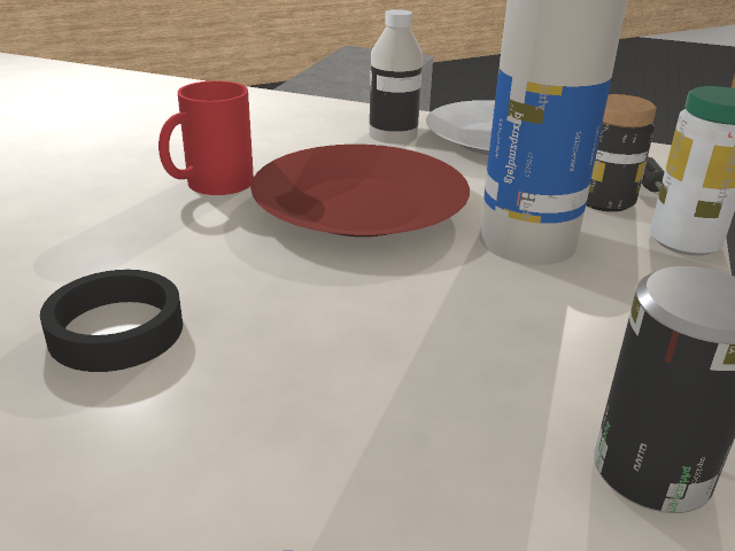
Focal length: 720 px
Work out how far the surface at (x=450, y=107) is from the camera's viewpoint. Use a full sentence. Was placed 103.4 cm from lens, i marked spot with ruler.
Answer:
In camera coordinates, the surface at (x=450, y=107) has a depth of 103.4 cm.
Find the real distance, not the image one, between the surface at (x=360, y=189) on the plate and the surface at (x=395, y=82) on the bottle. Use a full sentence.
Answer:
Measured point to point, the surface at (x=360, y=189) on the plate and the surface at (x=395, y=82) on the bottle are 18.3 cm apart.
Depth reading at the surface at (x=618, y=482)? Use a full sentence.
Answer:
The range from the camera to the surface at (x=618, y=482) is 44.5 cm.
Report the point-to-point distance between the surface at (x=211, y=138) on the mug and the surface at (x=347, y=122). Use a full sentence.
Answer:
The 3D distance between the surface at (x=211, y=138) on the mug and the surface at (x=347, y=122) comes to 29.8 cm.
